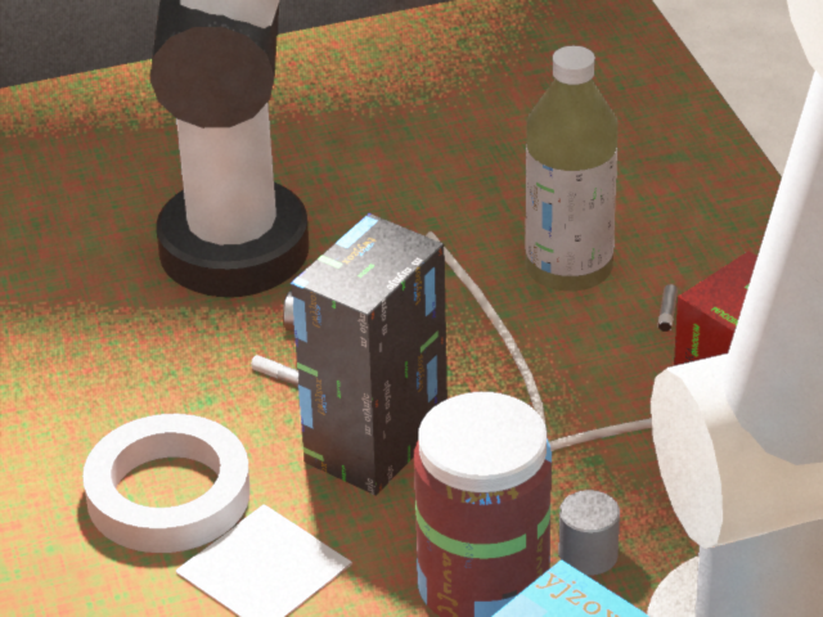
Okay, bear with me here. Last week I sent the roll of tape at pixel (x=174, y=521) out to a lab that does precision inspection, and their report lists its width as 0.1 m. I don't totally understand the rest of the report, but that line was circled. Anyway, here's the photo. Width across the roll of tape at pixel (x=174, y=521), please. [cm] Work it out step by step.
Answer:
Physical size = 10.0 cm (as stated)
No estimate is needed, so the answer is 10.0 cm.
